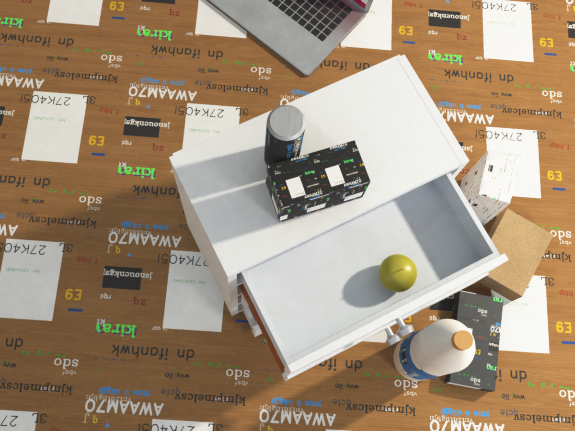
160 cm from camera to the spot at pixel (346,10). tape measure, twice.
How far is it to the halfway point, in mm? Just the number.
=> 800
